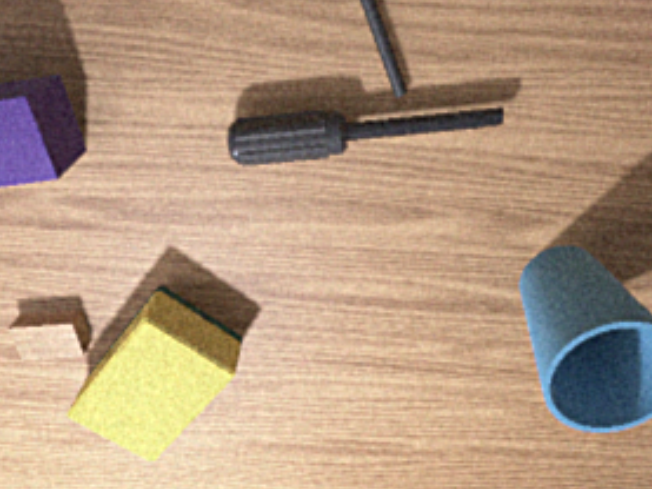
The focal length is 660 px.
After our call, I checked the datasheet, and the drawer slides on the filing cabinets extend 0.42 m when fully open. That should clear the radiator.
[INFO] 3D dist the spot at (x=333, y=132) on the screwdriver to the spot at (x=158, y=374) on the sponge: 0.17 m
